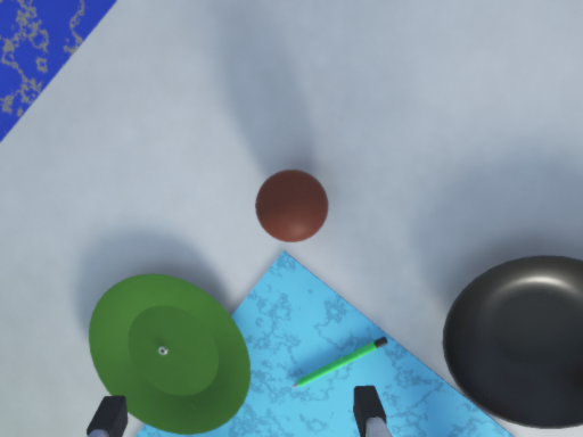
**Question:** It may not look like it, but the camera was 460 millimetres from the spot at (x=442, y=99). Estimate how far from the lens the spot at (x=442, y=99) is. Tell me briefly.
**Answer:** The z-distance from the camera to the spot at (x=442, y=99) is 460 millimetres.

